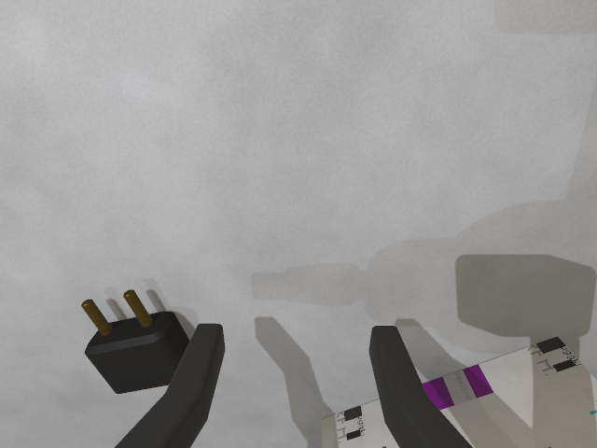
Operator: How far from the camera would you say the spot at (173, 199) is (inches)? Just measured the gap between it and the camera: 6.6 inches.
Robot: 6.6 inches
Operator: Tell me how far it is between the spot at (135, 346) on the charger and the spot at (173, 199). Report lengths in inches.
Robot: Approximately 3.3 inches
